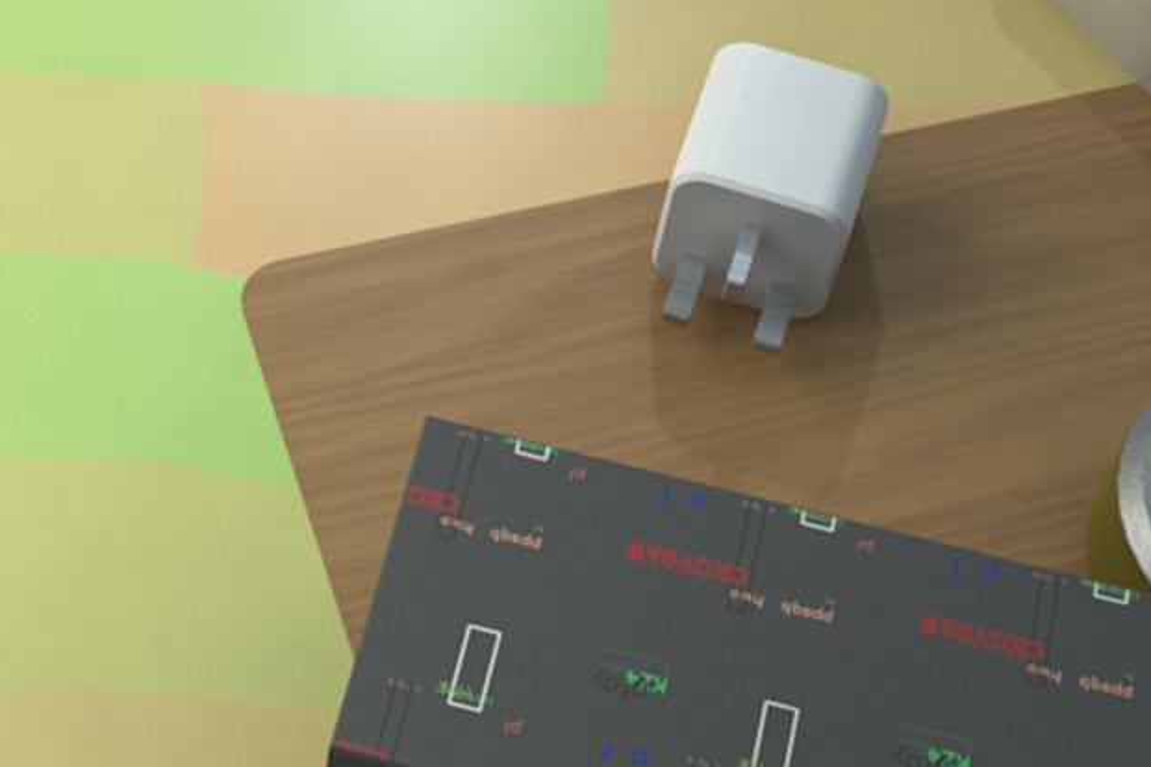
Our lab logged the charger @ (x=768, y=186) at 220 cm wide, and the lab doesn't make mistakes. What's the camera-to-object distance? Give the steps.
220 cm can't be right, so I'll go by the picture.
Physical size: about 4.2 cm
Endpoints: (675, 170), (852, 225)
Size in the image = sqrt((852 - 675)^2 + (225 - 170)^2) = 185 px
Focal length: about 2800 px
Depth = focal length * physical size / size in the image = 2800 * 4.2 / 185 = 63.6 cm
